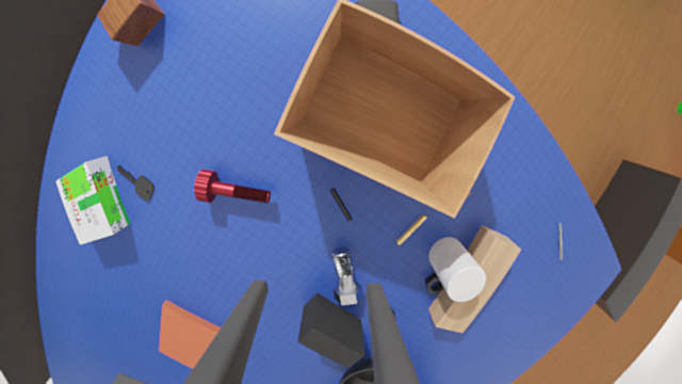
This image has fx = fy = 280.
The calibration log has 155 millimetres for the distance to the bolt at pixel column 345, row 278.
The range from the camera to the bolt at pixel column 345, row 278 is 155 millimetres.
